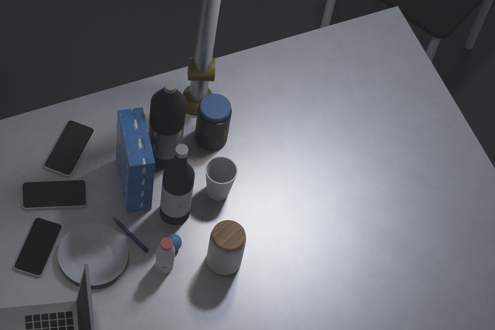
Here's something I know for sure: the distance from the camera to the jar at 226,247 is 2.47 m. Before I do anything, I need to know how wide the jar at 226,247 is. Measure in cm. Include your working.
Depth ≈ 247.0 cm (given)
Endpoints: (209, 243), (243, 251)
Size in pixels = √((243 − 209)² + (251 − 243)²) = 35 px
Focal length ≈ 1240 px
True size = depth × size in pixels / focal length = 247.0 × 35 / 1240 = 7.0 cm
